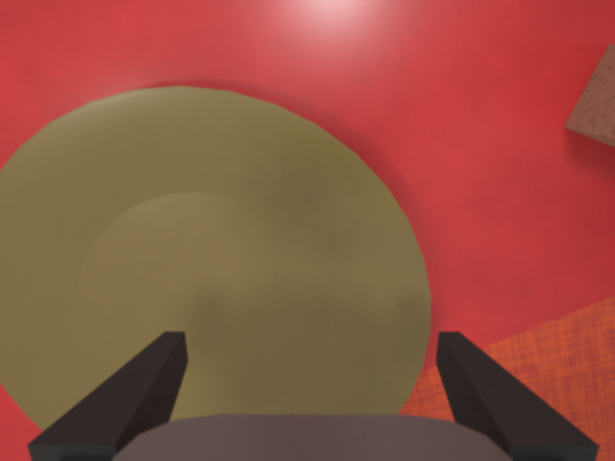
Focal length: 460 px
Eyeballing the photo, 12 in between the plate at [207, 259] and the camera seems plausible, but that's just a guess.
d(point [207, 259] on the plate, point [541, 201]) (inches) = 7
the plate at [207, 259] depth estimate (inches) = 10
